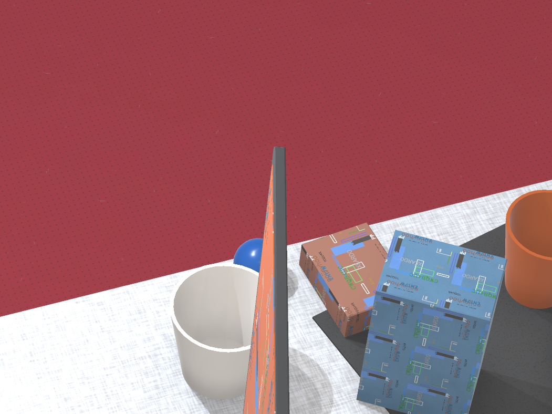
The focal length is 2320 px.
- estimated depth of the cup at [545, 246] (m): 2
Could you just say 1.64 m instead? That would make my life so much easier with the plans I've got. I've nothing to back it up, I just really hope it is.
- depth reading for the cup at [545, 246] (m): 2
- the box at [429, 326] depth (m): 1.81
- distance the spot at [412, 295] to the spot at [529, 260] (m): 0.17
